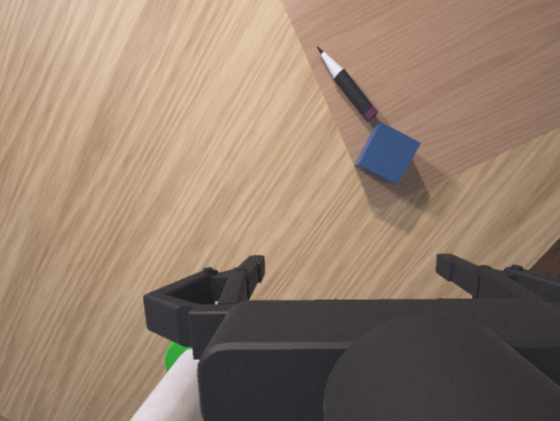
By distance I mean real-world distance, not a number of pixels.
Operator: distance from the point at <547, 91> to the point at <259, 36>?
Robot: 0.287m
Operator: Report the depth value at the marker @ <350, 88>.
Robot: 0.255m
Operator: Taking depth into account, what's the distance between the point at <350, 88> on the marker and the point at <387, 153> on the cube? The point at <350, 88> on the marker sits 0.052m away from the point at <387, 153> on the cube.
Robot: 0.052m
